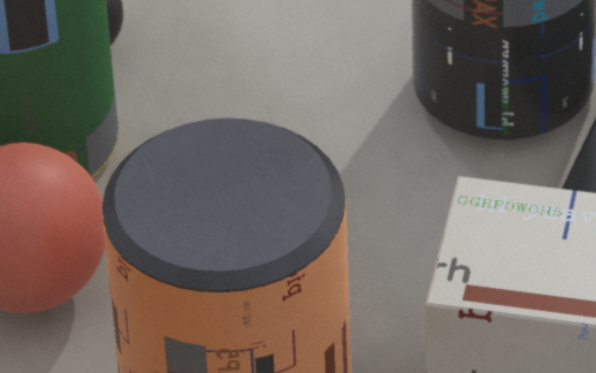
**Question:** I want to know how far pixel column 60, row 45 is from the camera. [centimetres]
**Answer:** approx. 114 cm

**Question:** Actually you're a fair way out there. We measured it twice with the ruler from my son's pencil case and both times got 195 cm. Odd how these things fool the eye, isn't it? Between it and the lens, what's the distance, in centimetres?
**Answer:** 195 cm

